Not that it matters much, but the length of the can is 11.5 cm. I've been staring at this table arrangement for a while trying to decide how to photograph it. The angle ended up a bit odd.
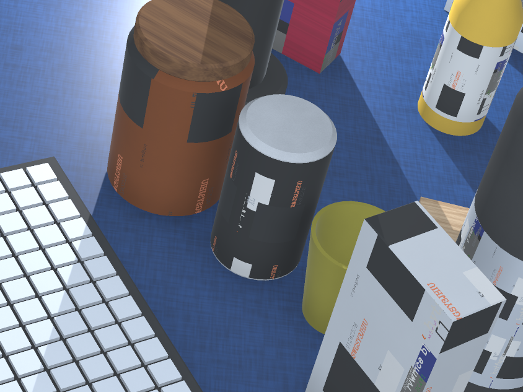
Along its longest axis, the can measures 11.5 cm.
